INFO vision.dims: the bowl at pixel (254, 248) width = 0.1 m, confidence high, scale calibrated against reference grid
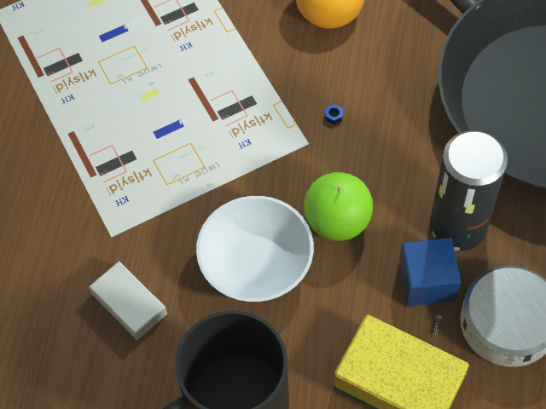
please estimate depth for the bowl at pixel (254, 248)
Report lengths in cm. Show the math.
Real size = 10.0 cm, as given
Edge pixels: (196, 248), (313, 248)
Apparent size = 313 - 196 = 117 px
Focal length ≈ 1180 px
Depth = focal length × real size / apparent size = 1180 × 10.0 / 117 = 100.9 cm
